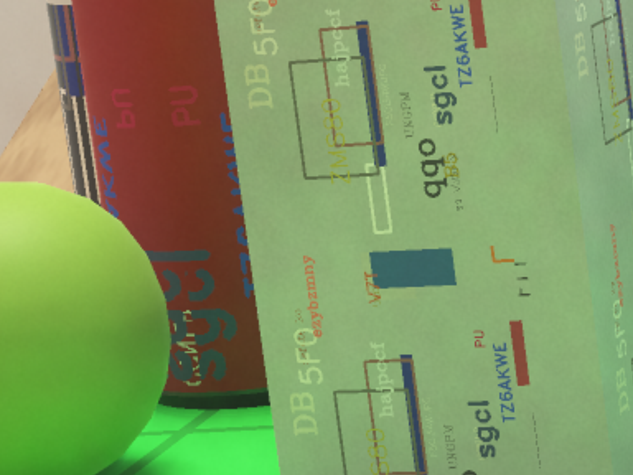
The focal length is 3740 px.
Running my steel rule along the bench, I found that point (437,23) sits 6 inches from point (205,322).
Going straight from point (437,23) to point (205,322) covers 6 inches.
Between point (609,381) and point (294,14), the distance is 3.9 inches.
